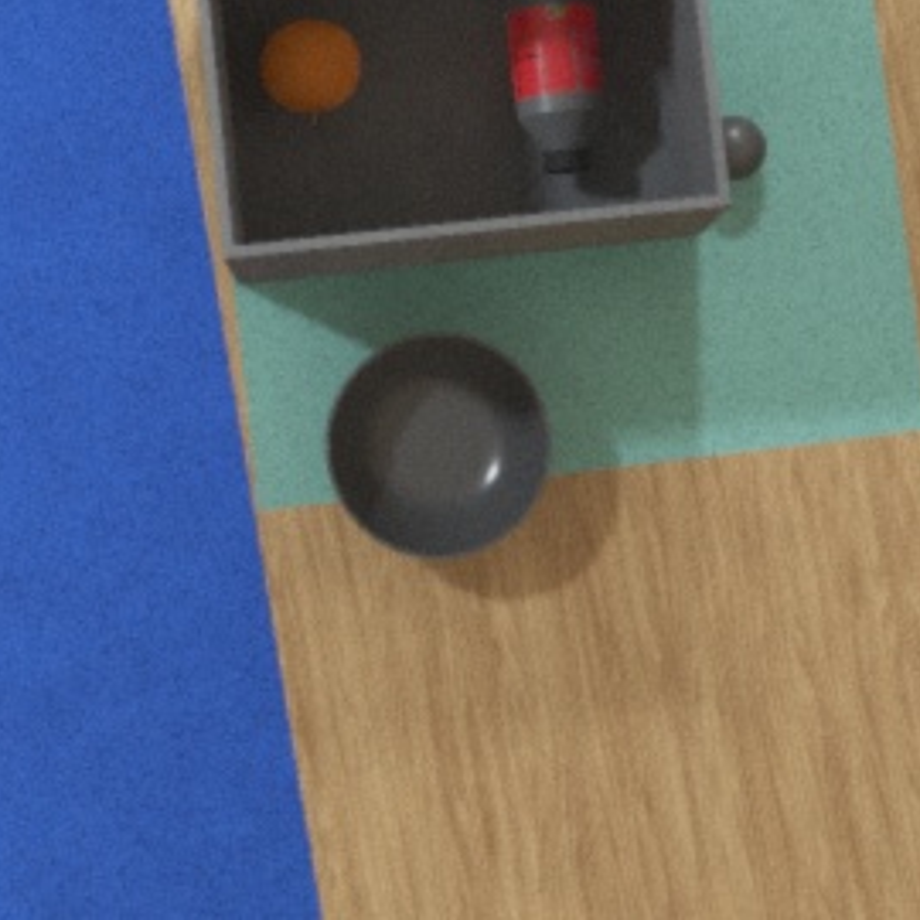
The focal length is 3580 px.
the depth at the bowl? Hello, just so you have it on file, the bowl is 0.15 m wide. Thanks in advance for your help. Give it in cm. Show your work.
Actual size ≈ 15.0 cm (from the question)
Endpoints: (325, 444), (550, 444)
Apparent size = 550 − 325 = 225 px
Distance = focal length × actual size / apparent size = 3580 × 15.0 / 225 = 238.7 cm
